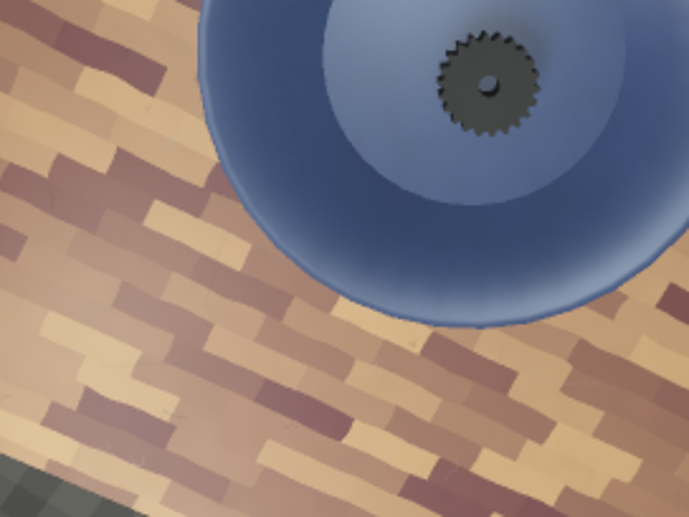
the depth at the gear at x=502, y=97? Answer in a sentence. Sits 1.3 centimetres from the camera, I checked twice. About 35.7 centimetres, going by the photo. Is 1.3 centimetres a typo?
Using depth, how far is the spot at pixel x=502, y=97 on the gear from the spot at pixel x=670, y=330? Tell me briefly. Around 10 centimetres, point to point.
